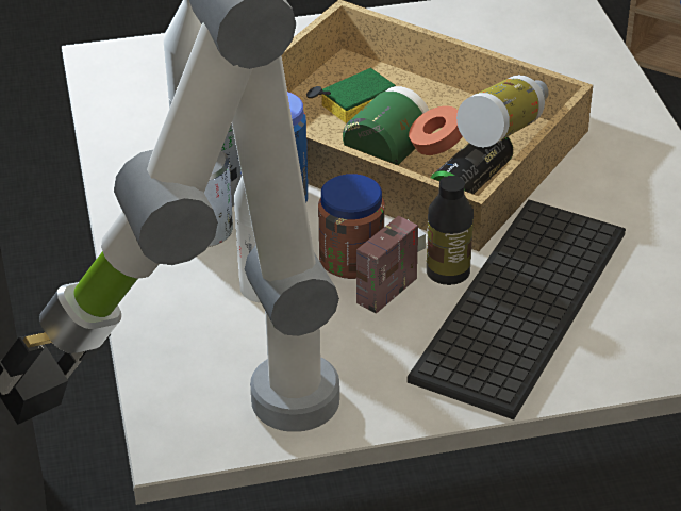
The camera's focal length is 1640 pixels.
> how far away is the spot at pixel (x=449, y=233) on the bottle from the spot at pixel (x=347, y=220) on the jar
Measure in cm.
~12 cm.
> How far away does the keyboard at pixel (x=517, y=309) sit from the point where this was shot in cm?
~192 cm.
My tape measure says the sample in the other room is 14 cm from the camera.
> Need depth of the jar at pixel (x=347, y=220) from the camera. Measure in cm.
~193 cm.
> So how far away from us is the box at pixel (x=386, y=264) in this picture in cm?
~191 cm.
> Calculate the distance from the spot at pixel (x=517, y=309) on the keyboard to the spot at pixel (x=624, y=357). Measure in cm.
~13 cm.
